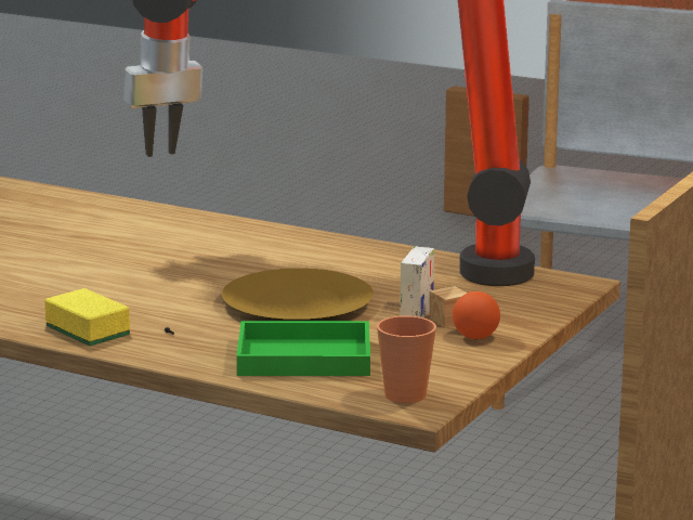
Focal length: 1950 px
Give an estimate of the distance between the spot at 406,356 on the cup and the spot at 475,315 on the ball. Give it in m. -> Around 0.23 metres.
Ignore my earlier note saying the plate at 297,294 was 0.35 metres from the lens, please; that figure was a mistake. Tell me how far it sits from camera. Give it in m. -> Around 2.87 metres.
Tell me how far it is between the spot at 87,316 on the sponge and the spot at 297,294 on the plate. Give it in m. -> Around 0.35 metres.
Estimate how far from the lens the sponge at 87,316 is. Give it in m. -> Around 2.67 metres.
